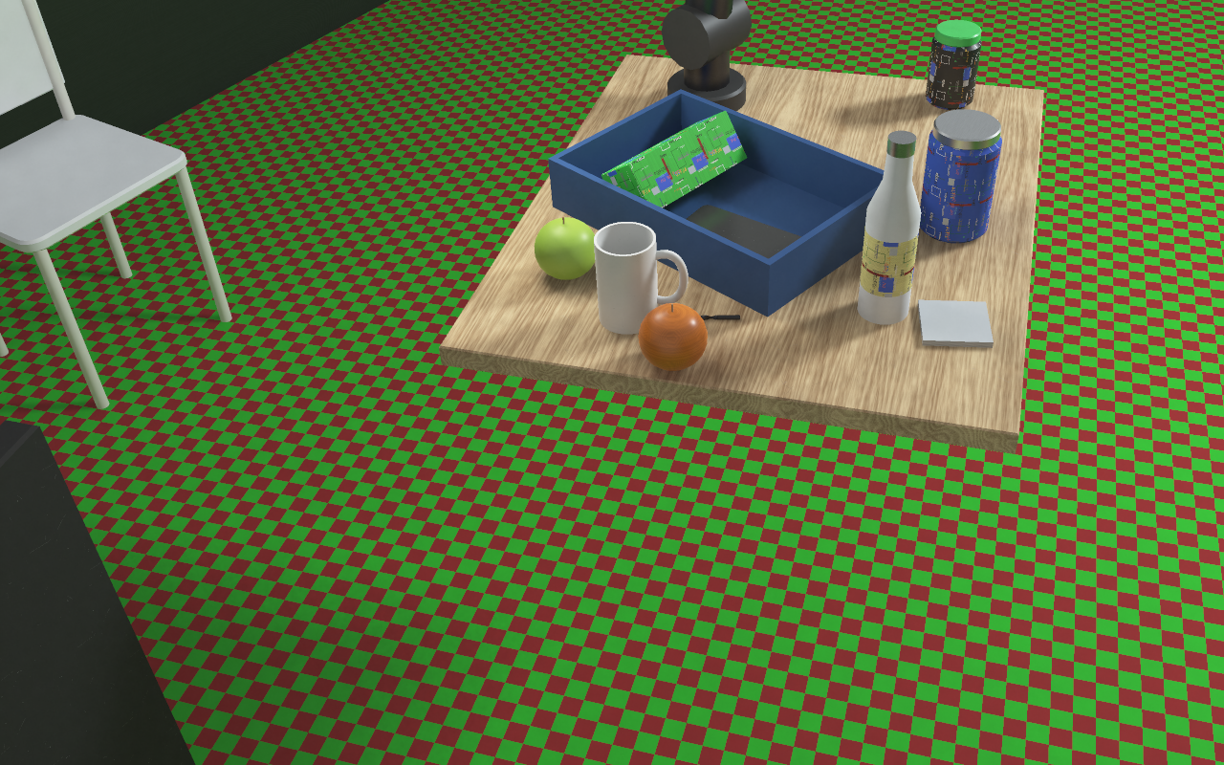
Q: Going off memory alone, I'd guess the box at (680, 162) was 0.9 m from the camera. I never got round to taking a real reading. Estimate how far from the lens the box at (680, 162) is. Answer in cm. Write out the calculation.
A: Physical size ~ 7.2 cm
Opposite edges: (663, 141), (689, 190)
Apparent size = sqrt((689 - 663)**2 + (190 - 141)**2) = 55 px
Focal length ~ 1240 px
Distance = focal length * physical size / apparent size = 1240 * 7.2 / 55 = 162.3 cm
